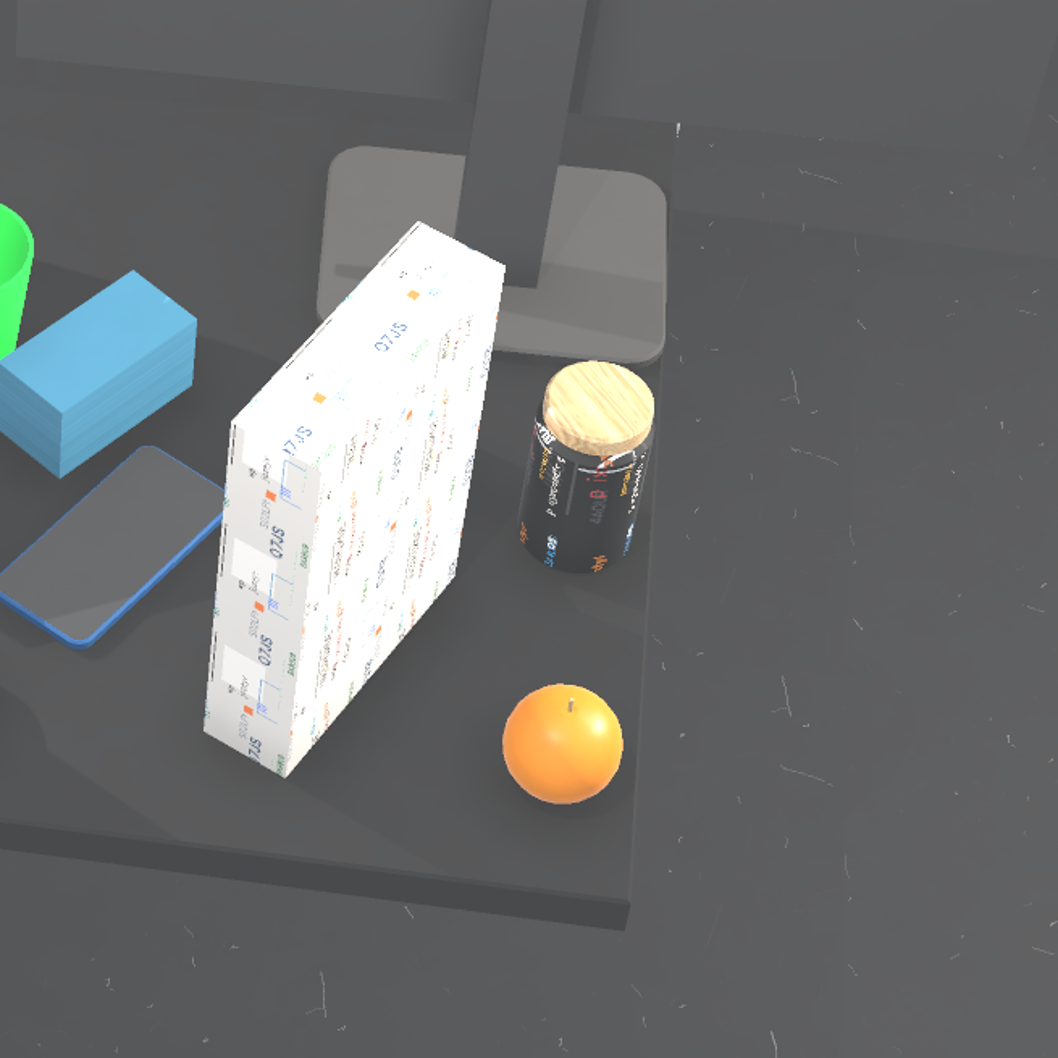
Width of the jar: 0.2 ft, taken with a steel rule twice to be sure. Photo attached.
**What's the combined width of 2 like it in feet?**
0.4 ft

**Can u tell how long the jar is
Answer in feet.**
0.4 ft

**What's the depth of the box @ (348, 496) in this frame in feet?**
5.8 ft

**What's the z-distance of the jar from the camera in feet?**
6.4 ft

